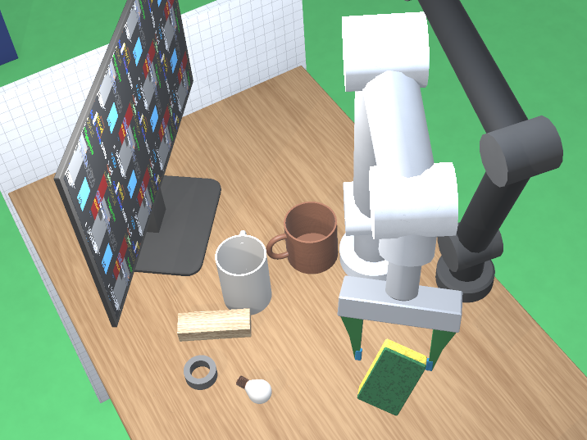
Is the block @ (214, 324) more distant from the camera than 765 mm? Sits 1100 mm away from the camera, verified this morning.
yes
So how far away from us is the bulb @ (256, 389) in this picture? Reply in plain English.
1032 mm.
